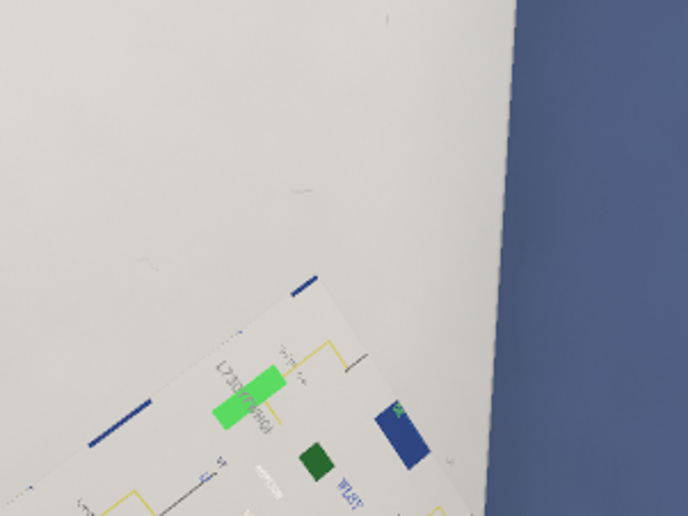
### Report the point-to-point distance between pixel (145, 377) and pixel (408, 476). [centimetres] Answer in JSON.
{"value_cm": 8.4}

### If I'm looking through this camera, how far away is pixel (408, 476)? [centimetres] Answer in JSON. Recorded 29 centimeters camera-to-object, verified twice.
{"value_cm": 29}

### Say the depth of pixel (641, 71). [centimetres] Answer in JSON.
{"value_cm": 23.1}

